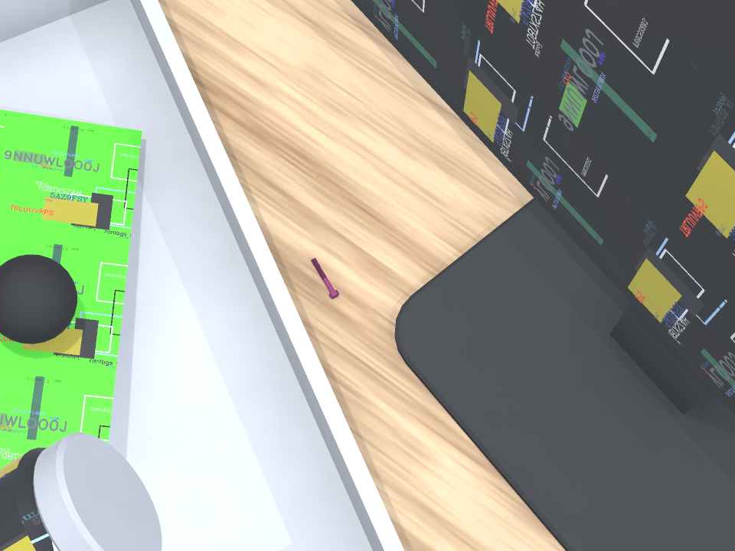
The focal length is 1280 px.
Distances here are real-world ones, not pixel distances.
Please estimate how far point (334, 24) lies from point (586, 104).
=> ~0.28 metres
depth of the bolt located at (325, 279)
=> ~0.68 metres
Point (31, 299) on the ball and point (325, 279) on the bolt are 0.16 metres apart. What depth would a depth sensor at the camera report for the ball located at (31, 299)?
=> ~0.58 metres
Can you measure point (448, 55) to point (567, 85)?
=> ~0.09 metres
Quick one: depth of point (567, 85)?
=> ~0.48 metres
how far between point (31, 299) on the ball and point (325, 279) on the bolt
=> 0.16 metres
